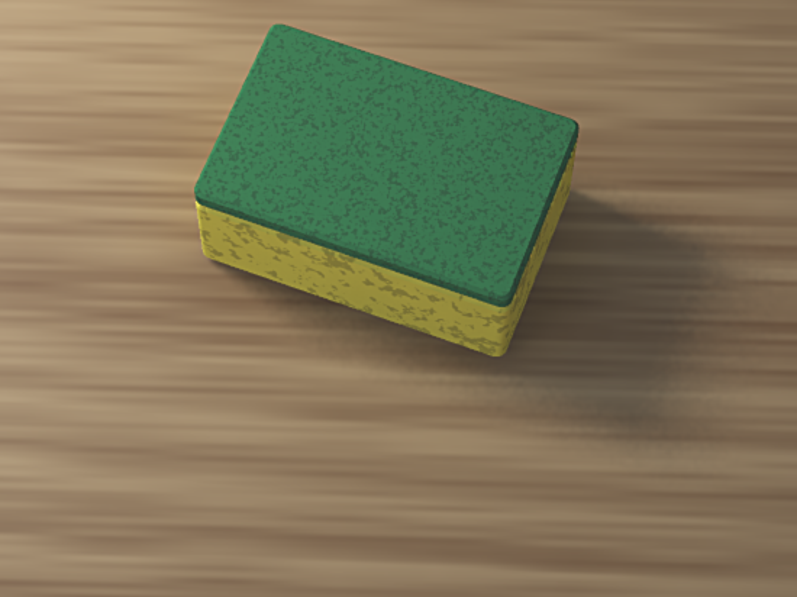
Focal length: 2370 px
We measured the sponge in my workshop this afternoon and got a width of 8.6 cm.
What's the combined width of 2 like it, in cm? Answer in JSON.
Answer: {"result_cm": 17.2}
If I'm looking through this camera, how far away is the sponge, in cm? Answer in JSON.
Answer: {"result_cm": 58.5}
